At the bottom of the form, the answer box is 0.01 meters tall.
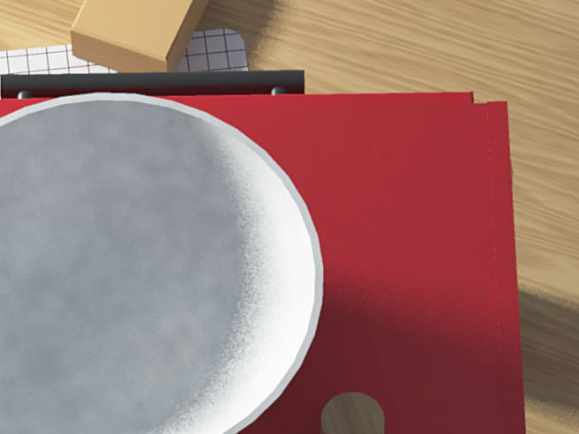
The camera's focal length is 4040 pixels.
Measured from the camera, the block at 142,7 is 1.87 meters away.
